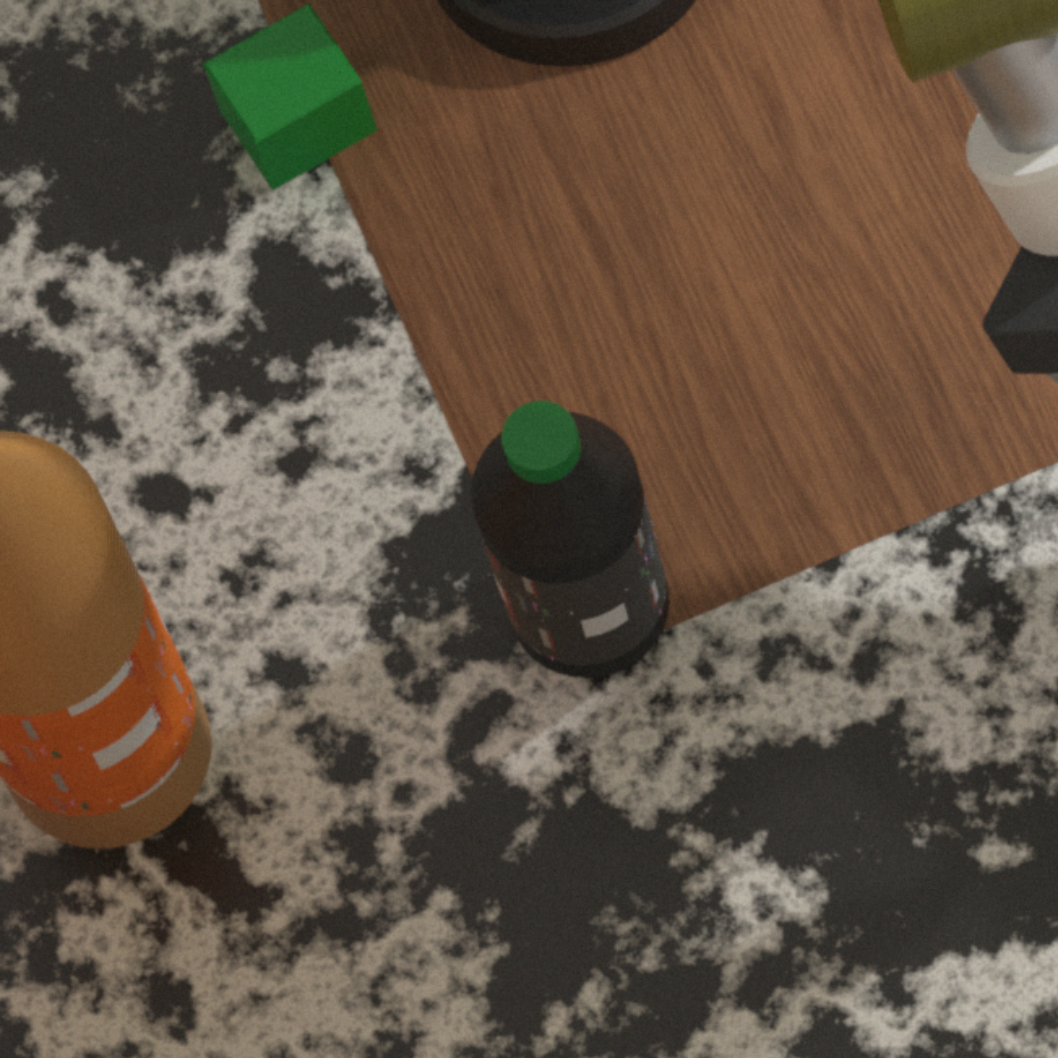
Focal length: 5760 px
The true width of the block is 0.06 m.
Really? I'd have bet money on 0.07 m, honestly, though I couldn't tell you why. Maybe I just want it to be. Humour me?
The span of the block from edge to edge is 0.06 m.
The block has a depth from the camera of 2.47 m.
